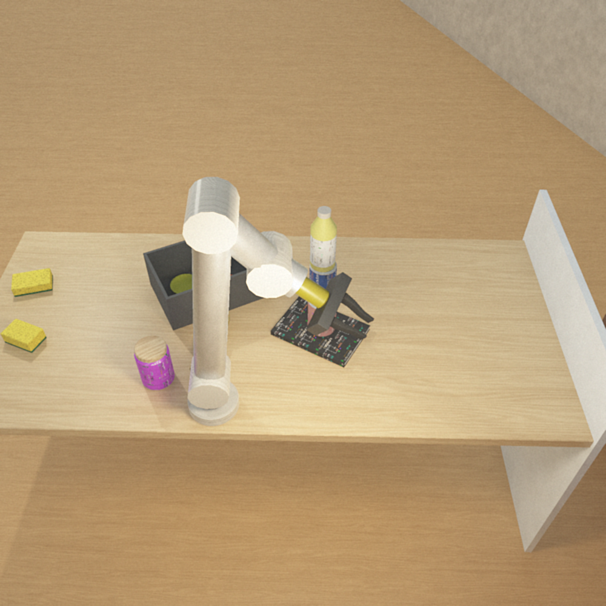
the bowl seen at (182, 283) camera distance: 177 cm
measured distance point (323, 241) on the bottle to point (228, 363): 36 cm
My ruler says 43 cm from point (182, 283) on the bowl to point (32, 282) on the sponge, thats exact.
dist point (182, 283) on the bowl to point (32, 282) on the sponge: 43 cm
